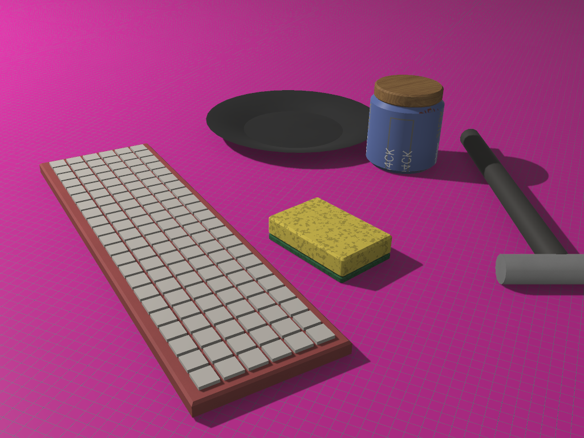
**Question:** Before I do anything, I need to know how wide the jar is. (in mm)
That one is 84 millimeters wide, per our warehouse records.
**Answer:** 84

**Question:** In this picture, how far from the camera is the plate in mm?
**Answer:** 920

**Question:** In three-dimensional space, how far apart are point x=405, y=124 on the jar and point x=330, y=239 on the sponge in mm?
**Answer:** 217

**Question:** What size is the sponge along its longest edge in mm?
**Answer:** 109

